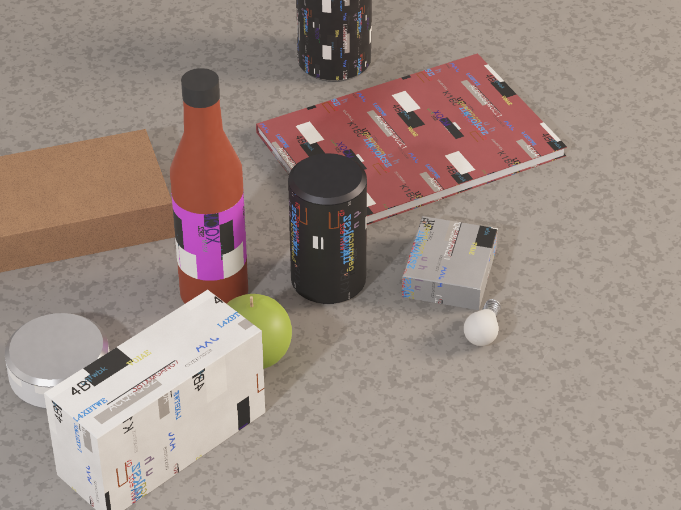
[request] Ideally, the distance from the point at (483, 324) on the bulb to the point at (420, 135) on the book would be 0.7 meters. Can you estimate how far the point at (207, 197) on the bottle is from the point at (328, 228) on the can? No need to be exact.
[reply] 0.1 meters
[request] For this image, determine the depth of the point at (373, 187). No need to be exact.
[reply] 1.7 meters
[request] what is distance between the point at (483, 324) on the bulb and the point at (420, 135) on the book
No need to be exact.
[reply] 0.3 meters
